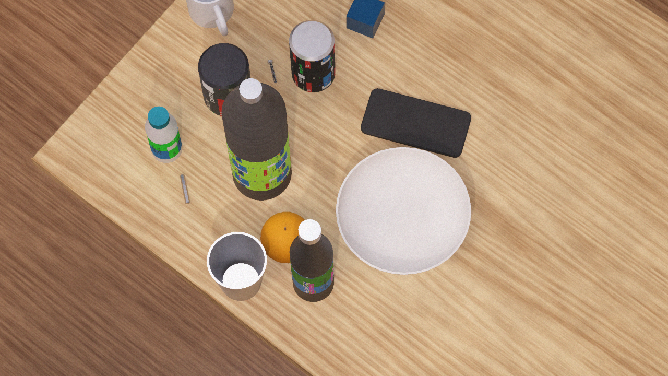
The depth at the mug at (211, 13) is 2.73 m.
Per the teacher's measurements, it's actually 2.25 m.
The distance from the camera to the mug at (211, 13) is 2.25 m.
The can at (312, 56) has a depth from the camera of 2.16 m.
